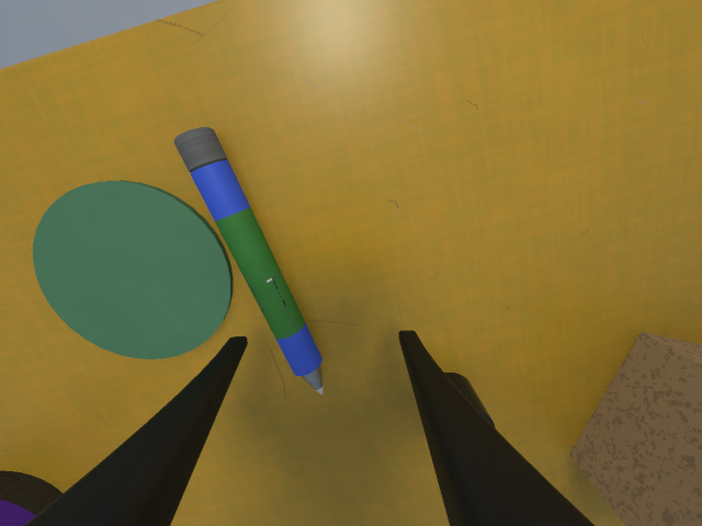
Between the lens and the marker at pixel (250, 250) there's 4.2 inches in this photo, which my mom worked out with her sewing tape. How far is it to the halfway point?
Going by the figure you gave, it's 2.1 inches.

